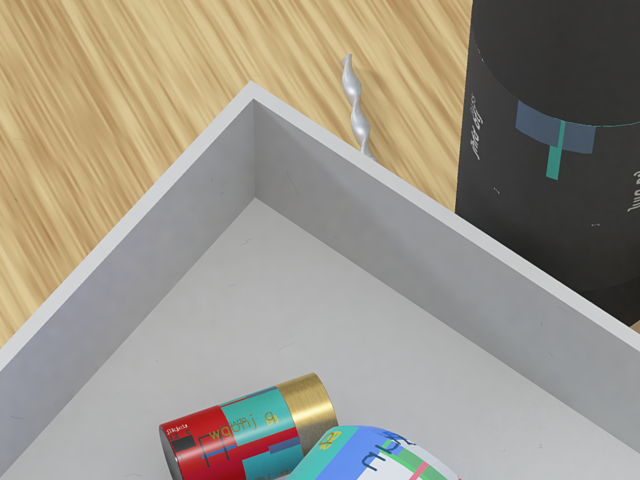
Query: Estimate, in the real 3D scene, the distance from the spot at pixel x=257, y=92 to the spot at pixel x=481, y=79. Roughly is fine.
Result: The Euclidean distance from the spot at pixel x=257, y=92 to the spot at pixel x=481, y=79 measures 11 cm.
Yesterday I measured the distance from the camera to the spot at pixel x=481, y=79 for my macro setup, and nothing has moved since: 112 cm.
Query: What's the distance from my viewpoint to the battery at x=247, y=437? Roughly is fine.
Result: Seen from the camera, the battery at x=247, y=437 lies at a depth of 117 cm.
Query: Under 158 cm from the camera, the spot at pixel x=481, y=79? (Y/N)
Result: Y
